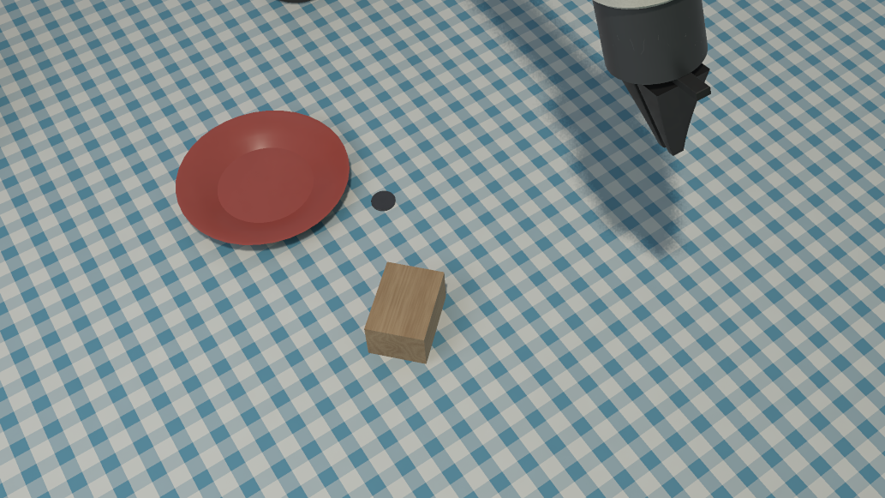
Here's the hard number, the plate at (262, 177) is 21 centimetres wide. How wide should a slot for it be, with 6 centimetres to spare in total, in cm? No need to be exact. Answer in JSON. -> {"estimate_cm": 27}
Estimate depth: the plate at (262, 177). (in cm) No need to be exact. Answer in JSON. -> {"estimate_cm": 135}
